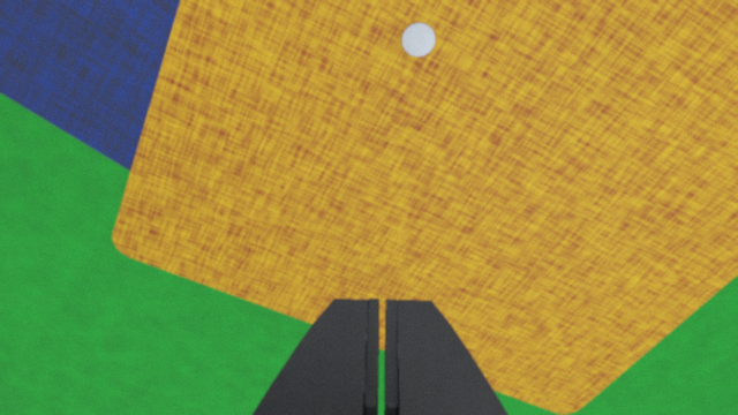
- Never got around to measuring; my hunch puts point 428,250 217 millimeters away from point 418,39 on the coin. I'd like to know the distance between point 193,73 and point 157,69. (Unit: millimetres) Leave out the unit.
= 23
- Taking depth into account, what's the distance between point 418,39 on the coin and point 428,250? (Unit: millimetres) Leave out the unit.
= 161
